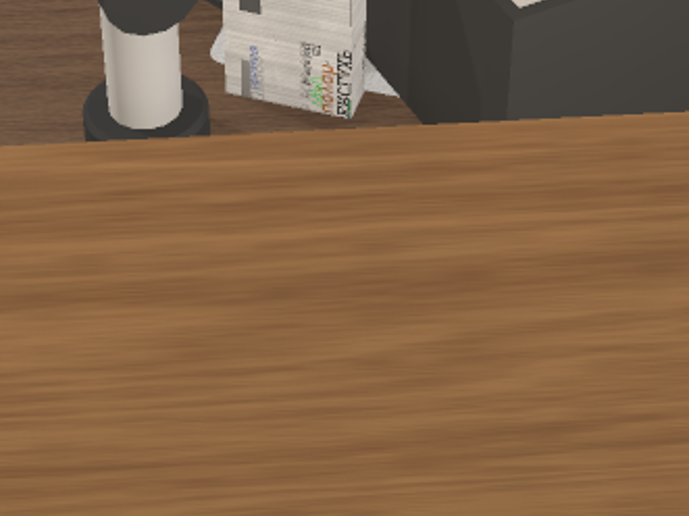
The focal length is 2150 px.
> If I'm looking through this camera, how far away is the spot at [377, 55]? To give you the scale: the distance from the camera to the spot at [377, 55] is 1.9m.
1.9m.
